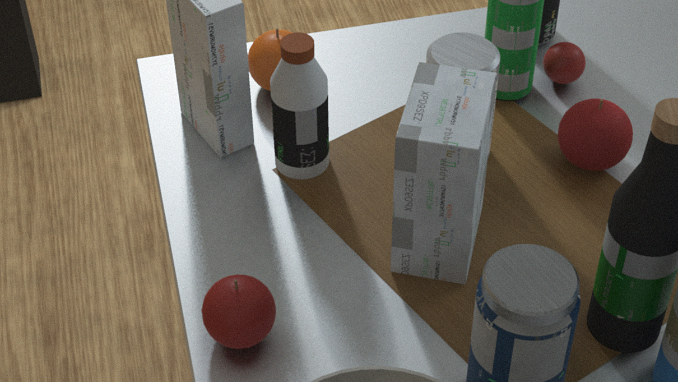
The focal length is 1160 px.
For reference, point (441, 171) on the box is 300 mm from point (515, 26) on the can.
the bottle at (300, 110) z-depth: 1222 mm
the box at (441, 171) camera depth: 1078 mm
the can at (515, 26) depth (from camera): 1305 mm
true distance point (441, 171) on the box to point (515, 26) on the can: 300 mm
